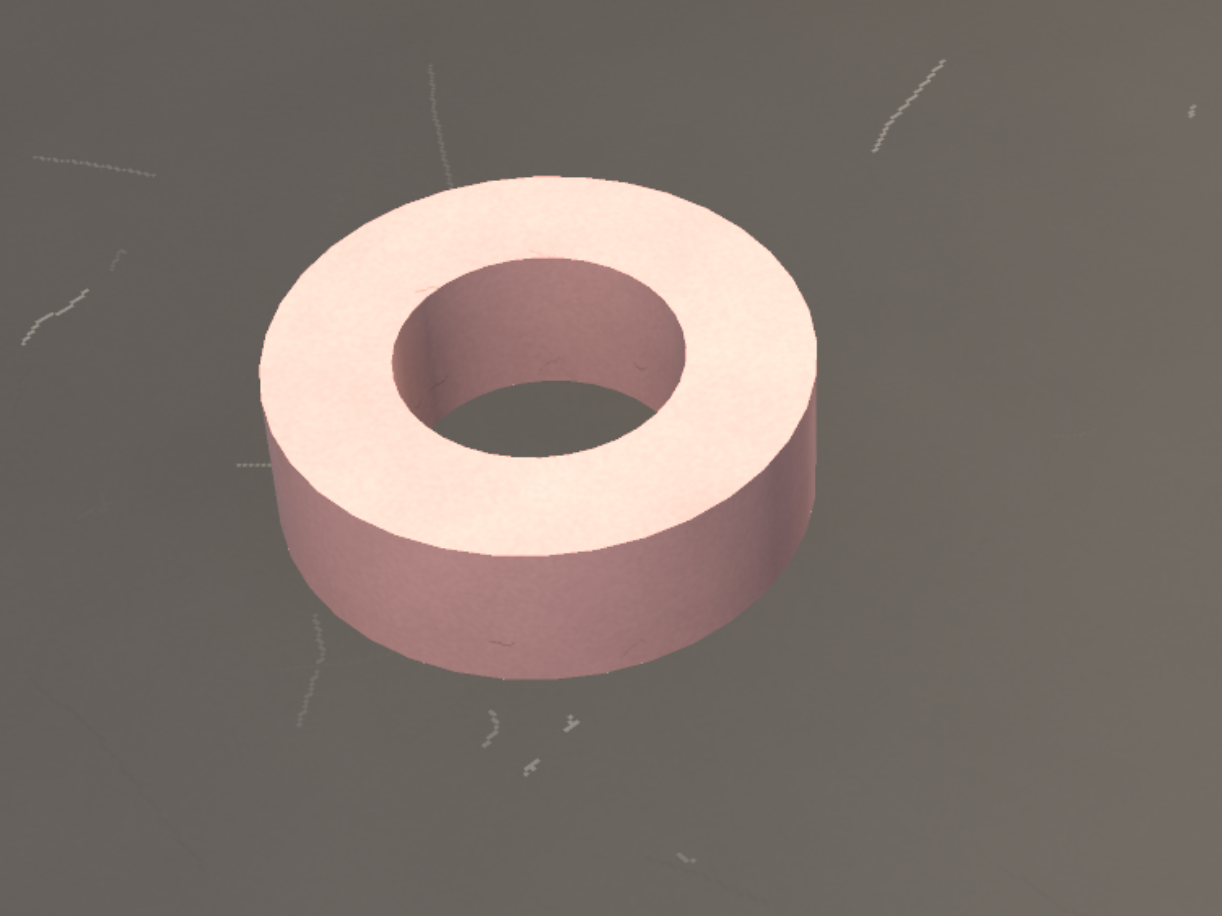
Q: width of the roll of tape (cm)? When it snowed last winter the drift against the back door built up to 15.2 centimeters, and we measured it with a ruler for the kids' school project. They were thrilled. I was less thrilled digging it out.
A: 5.8
